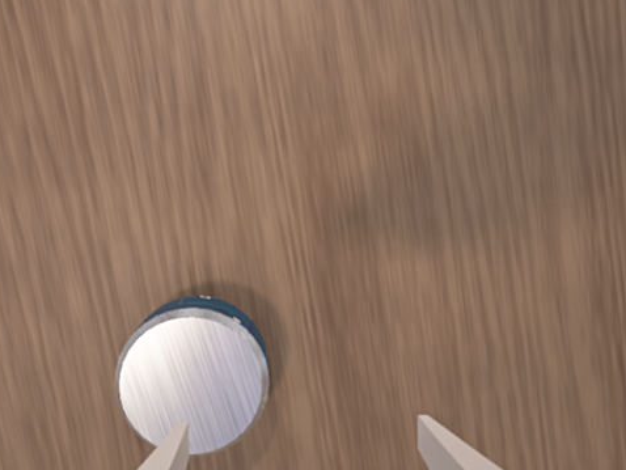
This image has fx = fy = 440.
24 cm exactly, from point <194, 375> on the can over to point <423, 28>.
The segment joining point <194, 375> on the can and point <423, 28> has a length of 24 cm.
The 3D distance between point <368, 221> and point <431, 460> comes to 16.6 cm.
